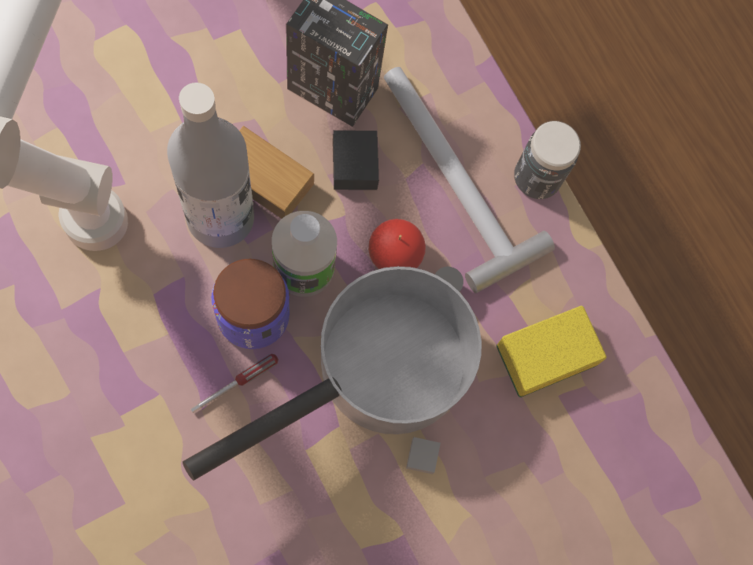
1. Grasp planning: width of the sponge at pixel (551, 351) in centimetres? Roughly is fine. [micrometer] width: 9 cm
9 cm
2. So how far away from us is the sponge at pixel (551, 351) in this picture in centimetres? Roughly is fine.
152 cm
